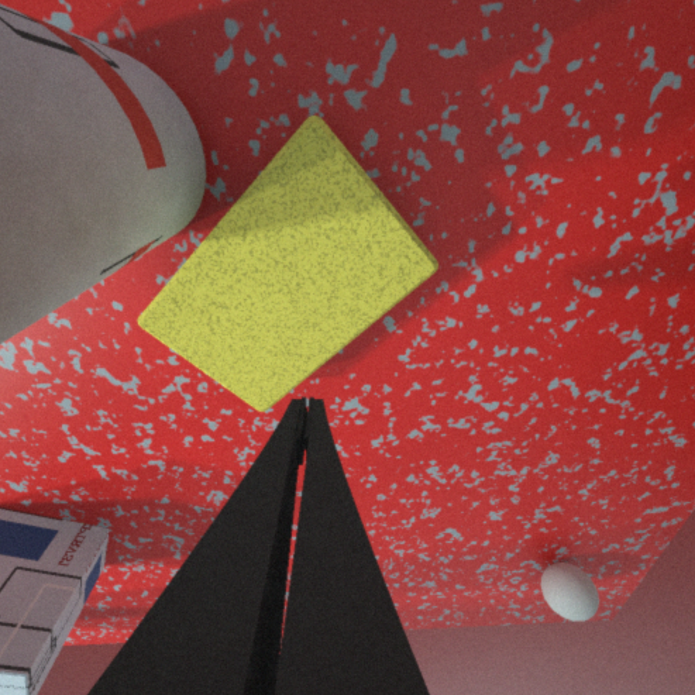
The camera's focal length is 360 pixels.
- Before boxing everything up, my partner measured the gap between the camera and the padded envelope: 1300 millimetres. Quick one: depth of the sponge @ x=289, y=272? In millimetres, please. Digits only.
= 142
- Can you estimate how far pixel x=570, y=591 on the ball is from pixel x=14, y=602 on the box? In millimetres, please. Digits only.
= 381
